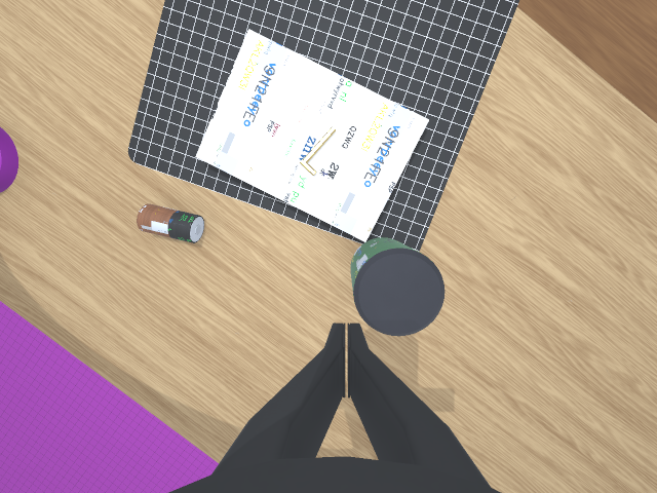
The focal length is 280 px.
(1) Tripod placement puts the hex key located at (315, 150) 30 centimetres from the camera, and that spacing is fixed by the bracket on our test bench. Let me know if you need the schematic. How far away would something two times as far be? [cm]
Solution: 60 centimetres
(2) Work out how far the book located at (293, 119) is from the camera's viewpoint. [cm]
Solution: 30.3 centimetres
